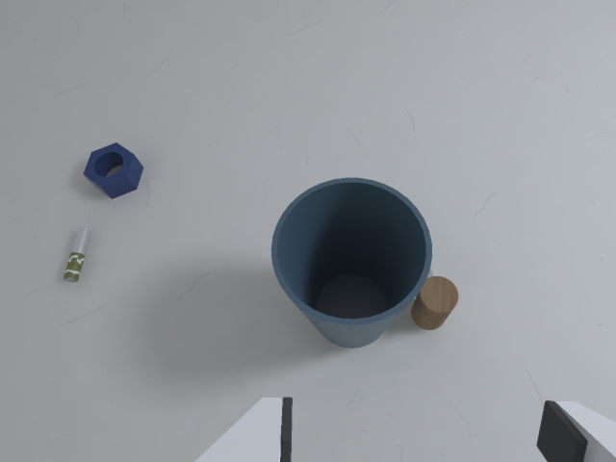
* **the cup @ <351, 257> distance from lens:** 32.3cm.
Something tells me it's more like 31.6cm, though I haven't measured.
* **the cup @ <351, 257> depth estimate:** 32.3cm.
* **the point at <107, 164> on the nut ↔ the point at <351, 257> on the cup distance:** 23.1cm.
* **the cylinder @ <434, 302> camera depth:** 28.8cm.
